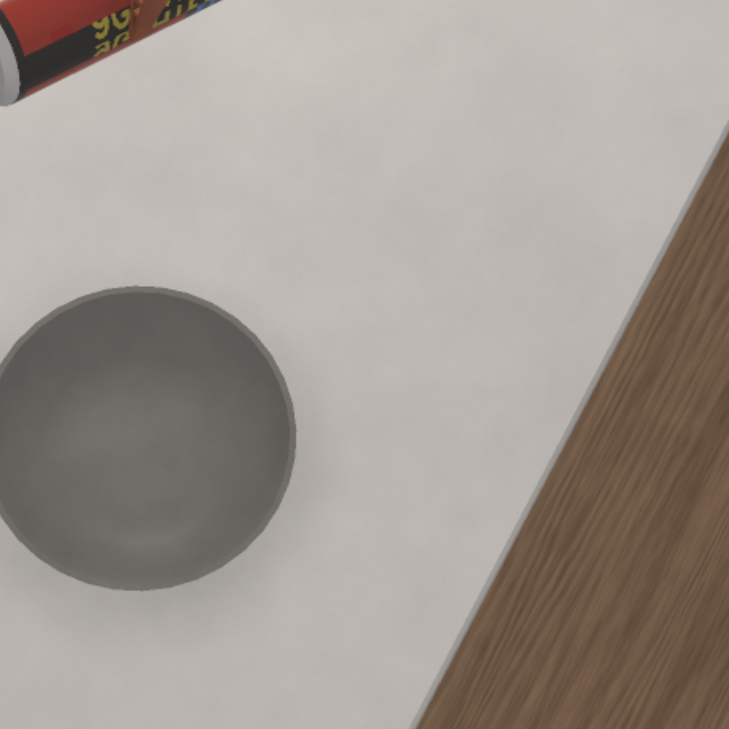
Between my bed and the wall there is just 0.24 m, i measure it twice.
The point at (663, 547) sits 2.09 m from the camera.
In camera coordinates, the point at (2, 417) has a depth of 1.36 m.
